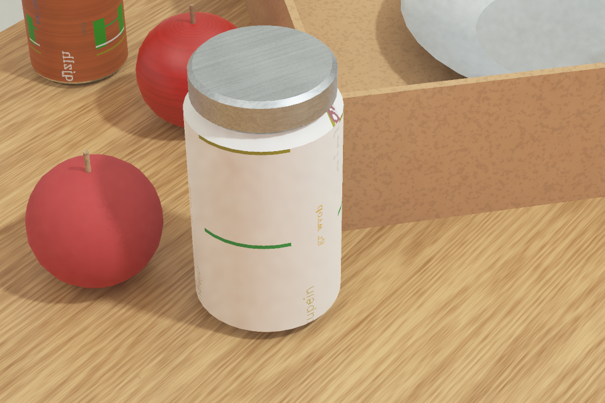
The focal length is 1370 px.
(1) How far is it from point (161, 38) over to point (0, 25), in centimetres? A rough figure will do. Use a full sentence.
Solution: The direct distance between point (161, 38) and point (0, 25) works out to 145 cm.
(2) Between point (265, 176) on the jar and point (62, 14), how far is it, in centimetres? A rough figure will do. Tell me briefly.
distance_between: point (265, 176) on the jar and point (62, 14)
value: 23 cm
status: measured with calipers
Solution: Straight-line distance, point (265, 176) on the jar to point (62, 14): 23 cm.
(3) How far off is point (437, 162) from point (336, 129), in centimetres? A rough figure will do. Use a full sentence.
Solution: The direct distance between point (336, 129) and point (437, 162) works out to 10 cm.
